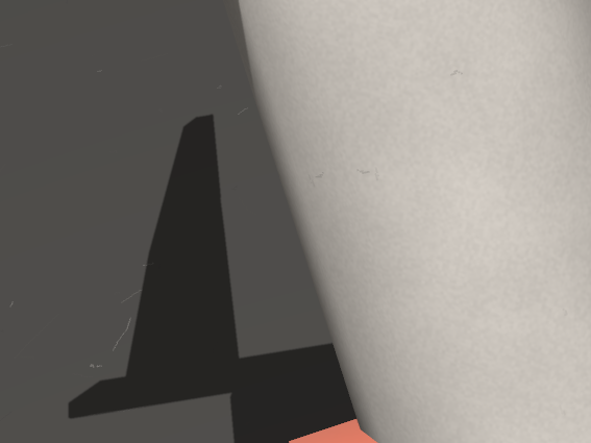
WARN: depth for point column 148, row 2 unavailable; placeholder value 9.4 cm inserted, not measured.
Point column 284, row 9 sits 43.5 cm from the camera.
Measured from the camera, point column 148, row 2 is 95.4 cm away.
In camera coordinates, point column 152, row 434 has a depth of 81.1 cm.
